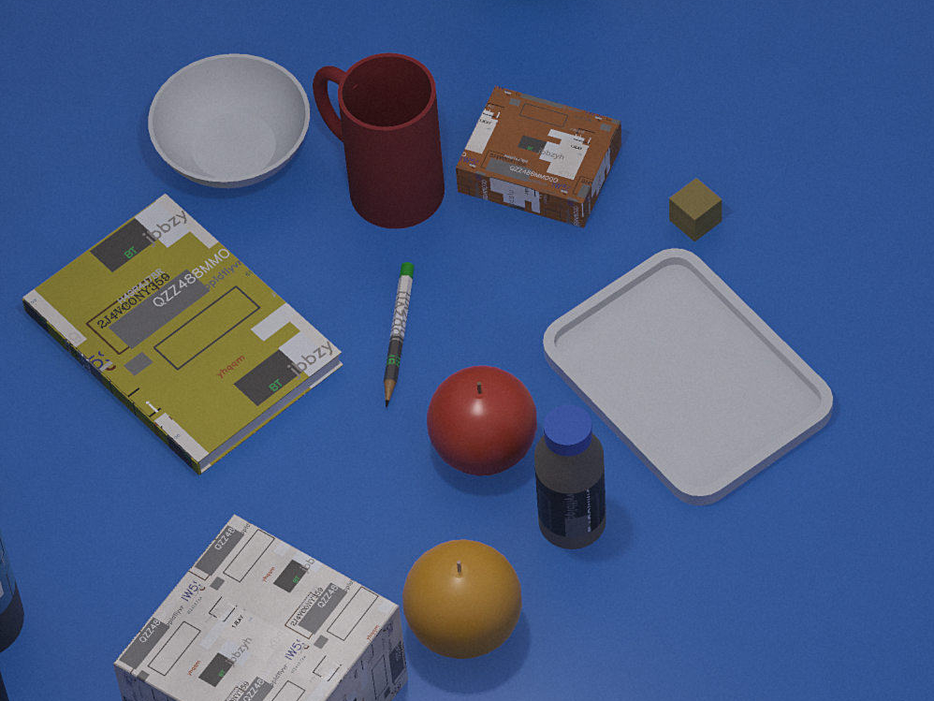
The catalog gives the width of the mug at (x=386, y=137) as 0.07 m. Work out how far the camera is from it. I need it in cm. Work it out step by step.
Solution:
Actual size: about 7.0 cm (from the question)
Opposite edges: (344, 152), (439, 129)
Size in pixels = sqrt((439 - 344)^2 + (152 - 129)^2) = 98 px
Focal length: about 3870 px
Depth = focal length * actual size / size in pixels = 3870 * 7.0 / 98 = 276.4 cm
